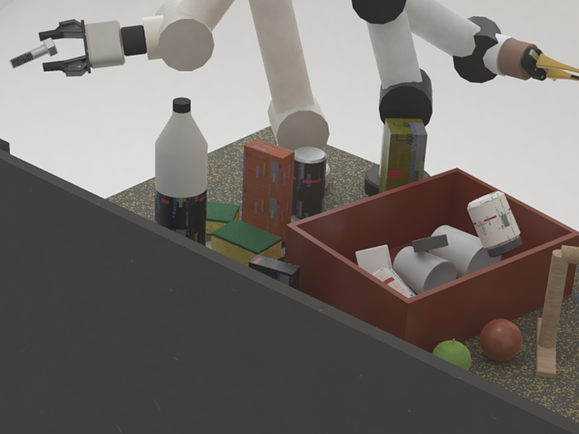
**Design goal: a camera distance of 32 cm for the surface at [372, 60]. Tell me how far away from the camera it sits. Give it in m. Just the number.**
5.79

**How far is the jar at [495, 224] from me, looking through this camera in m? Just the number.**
2.23

